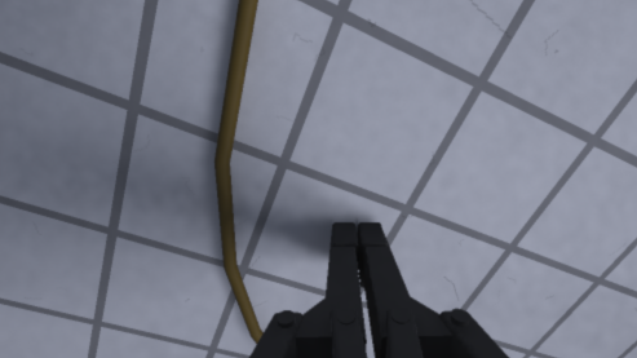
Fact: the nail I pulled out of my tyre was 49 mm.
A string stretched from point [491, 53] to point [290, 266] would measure 115 mm.
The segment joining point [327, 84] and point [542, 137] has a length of 85 mm.
